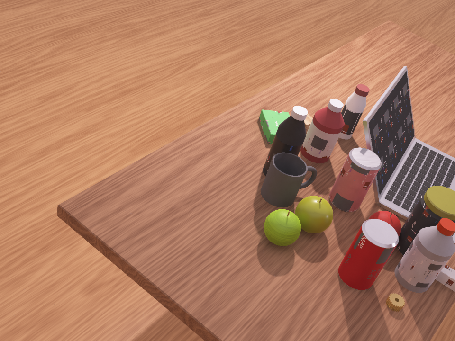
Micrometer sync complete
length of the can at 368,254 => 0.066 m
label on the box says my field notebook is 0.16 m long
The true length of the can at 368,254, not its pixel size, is 0.066 m.
